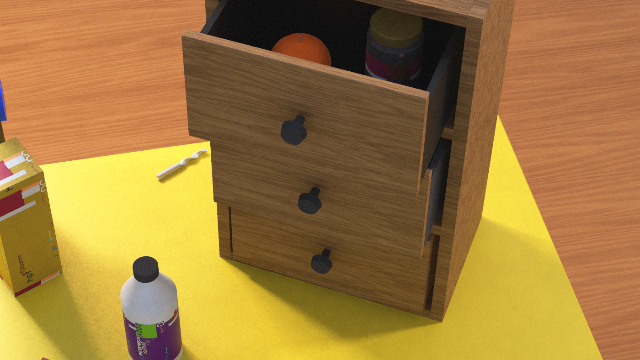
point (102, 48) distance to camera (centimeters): 313
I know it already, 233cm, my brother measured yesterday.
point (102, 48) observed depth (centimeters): 233
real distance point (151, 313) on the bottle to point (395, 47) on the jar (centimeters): 32
